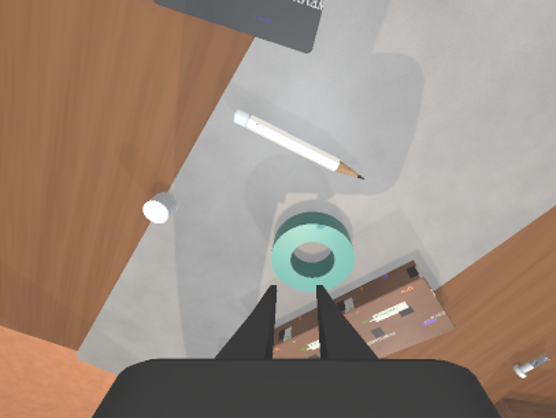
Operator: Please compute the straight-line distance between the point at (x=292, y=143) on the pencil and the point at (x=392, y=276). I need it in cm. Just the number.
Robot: 13
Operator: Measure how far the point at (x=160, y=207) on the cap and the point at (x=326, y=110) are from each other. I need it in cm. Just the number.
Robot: 13
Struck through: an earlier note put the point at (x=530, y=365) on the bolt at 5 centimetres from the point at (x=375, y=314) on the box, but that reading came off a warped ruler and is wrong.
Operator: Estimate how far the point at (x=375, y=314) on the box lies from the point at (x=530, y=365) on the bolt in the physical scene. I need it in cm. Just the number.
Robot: 19
